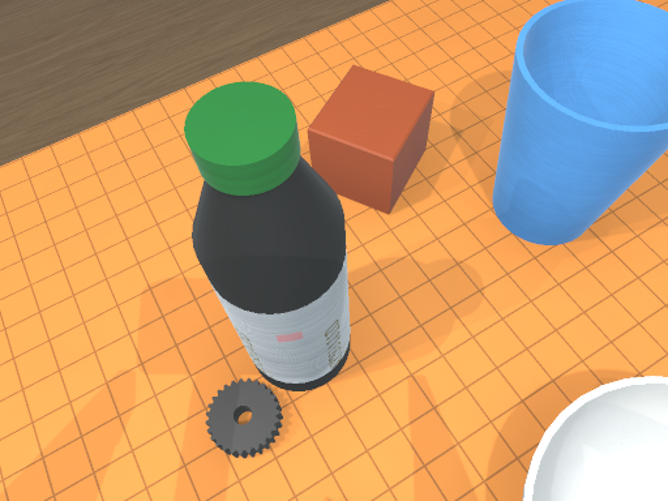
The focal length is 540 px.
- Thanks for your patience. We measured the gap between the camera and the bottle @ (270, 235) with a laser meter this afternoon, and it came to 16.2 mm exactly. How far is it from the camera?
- It looks closer to 16.2 cm, so I'd double-check that 16.2 mm.
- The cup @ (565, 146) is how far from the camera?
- 23.3 cm
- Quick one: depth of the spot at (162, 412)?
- 27.4 cm
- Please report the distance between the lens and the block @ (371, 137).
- 29 cm
